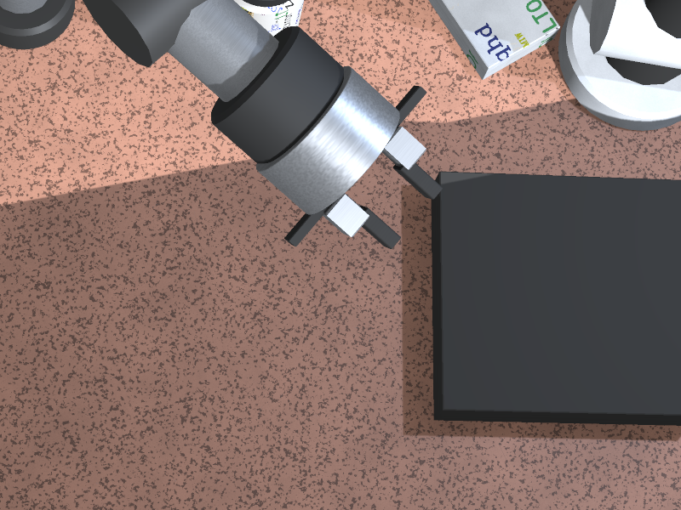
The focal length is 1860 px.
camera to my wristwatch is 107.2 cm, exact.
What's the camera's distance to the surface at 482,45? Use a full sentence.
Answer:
The range from the camera to the surface at 482,45 is 144.1 cm.
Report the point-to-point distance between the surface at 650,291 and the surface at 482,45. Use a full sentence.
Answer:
In the real scene, the surface at 650,291 and the surface at 482,45 are separated by 23.2 cm, point to point.
